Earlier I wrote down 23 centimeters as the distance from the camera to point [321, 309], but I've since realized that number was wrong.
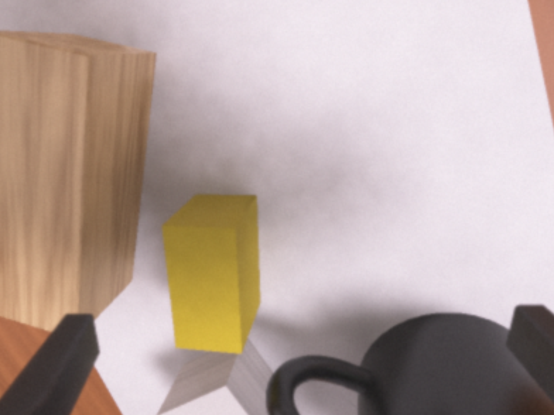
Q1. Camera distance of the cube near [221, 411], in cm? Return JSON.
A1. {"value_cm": 17.7}

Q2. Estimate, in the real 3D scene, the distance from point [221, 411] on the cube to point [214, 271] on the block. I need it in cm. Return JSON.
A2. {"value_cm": 6}

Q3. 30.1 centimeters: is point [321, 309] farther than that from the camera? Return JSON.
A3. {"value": false}

